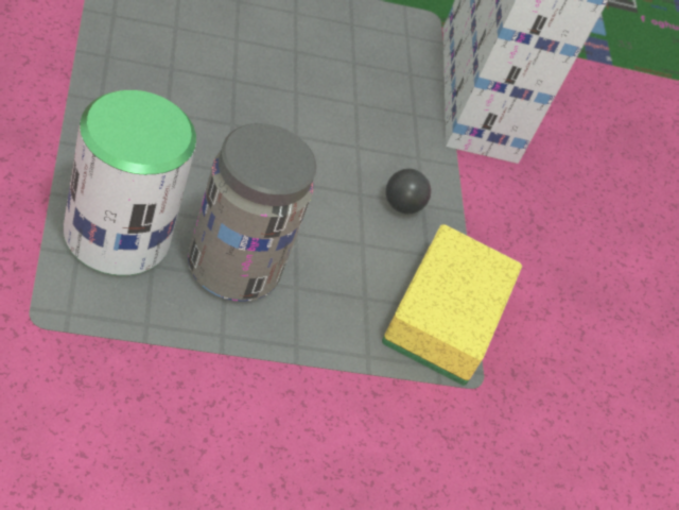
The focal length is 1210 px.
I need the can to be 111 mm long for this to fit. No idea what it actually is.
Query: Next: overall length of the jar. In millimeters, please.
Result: 124 mm
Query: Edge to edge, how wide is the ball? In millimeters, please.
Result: 34 mm
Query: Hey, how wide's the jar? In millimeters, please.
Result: 65 mm
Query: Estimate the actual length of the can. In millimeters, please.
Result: 125 mm
